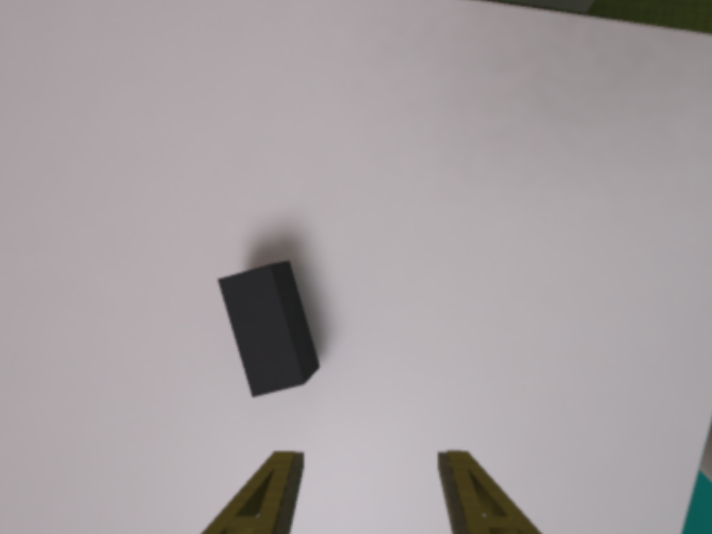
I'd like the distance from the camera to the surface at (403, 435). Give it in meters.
0.342 metres
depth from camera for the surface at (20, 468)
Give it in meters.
0.381 metres
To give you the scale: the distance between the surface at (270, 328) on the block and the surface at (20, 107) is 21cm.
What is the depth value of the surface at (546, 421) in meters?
0.325 metres
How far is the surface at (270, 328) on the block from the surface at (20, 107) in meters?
0.21 metres
